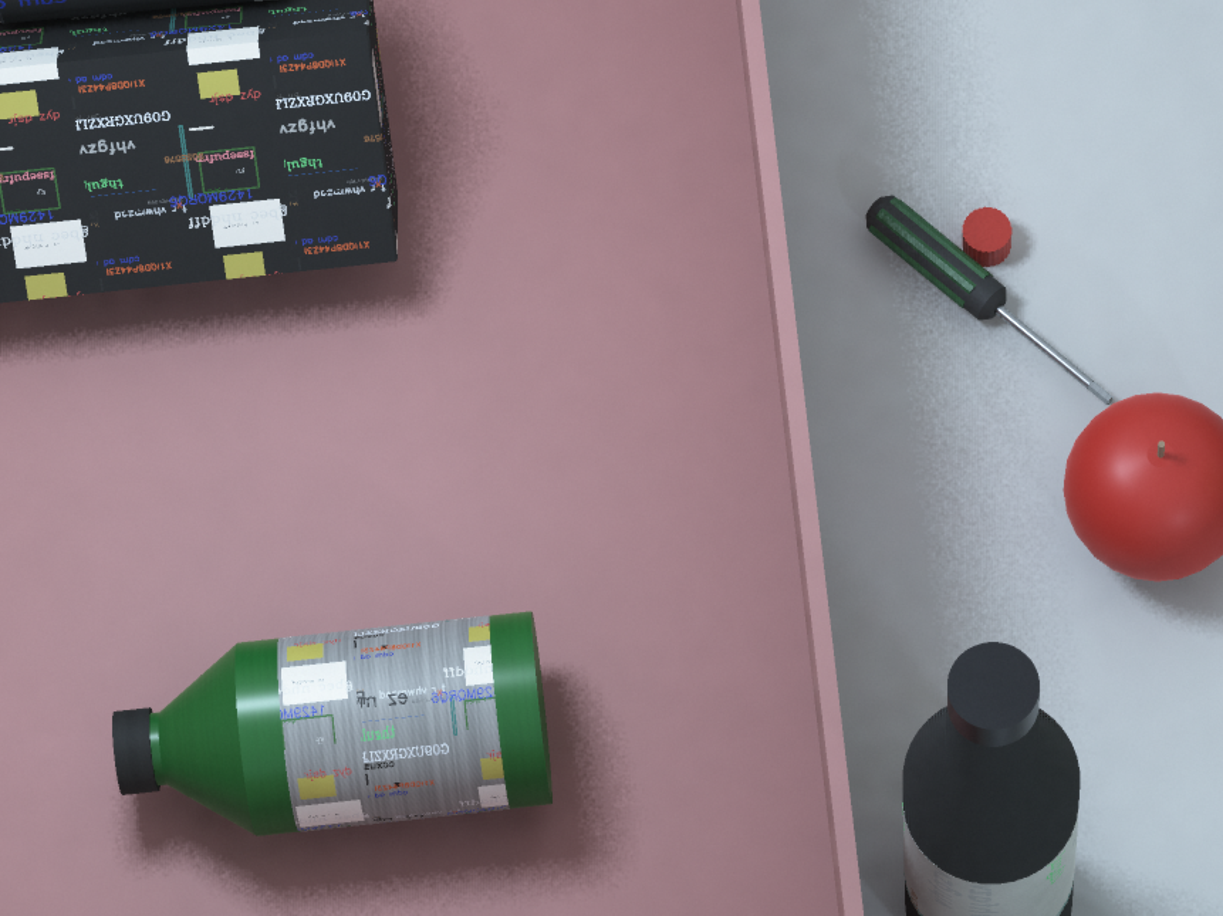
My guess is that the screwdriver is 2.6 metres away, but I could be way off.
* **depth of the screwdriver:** 2.17 metres.
